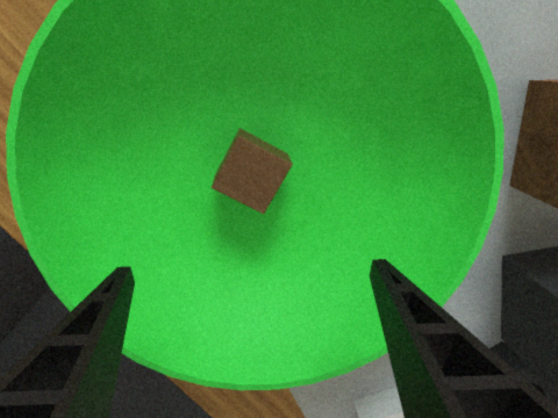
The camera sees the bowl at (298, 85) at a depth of 7 in.
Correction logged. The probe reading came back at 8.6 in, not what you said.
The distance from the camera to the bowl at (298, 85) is 8.6 in.
